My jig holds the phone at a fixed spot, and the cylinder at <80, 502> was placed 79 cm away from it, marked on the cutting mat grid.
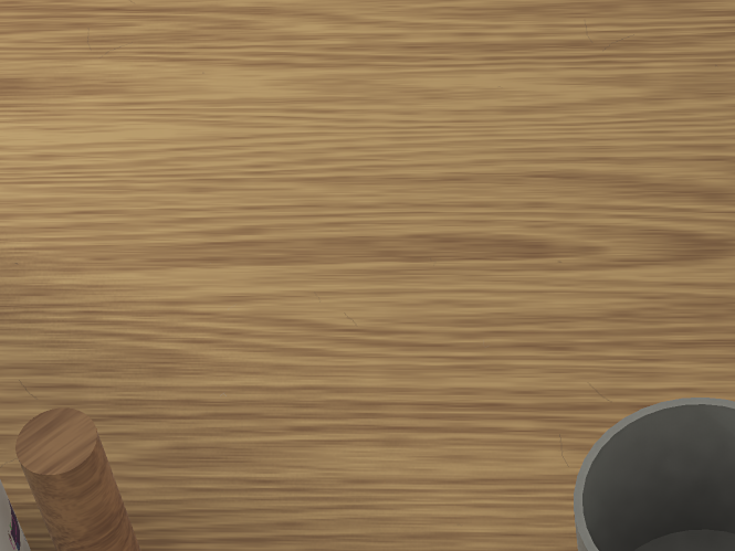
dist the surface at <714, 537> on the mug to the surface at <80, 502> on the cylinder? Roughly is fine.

22 cm

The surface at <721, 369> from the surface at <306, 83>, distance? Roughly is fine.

I get 24 cm.

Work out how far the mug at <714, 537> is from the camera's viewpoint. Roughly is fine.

It's 81 cm away.

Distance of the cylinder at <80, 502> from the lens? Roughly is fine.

You said it's 79 cm.

